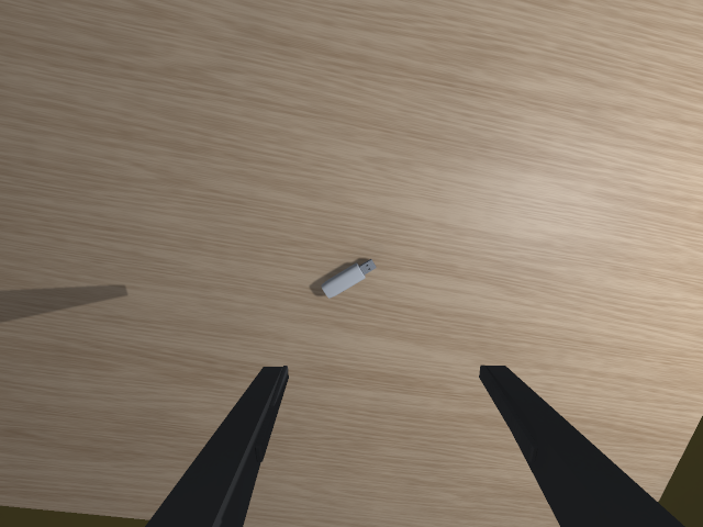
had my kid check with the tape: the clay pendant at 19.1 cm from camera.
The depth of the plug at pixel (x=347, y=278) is 25.5 cm.
